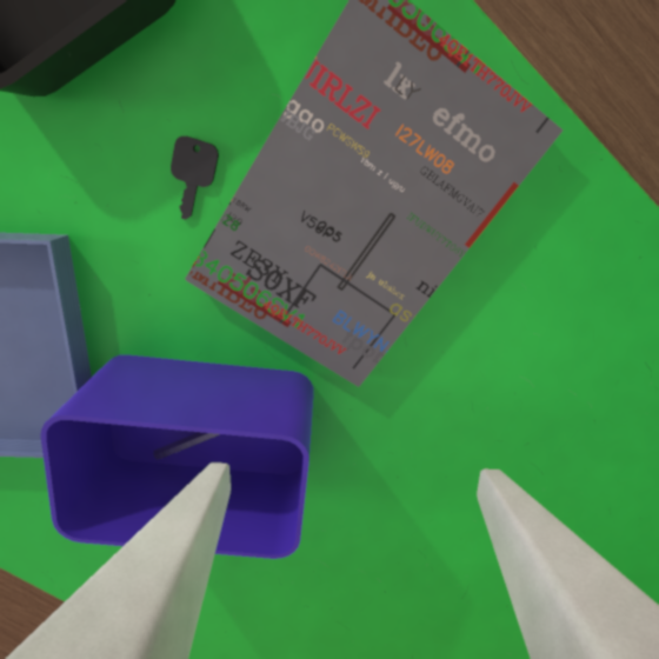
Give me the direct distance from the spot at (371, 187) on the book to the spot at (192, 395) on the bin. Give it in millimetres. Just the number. 158
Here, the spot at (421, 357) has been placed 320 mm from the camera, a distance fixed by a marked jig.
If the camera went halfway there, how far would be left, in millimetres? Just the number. 160
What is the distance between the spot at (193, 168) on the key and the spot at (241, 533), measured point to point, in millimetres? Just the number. 223
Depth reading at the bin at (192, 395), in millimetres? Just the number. 279
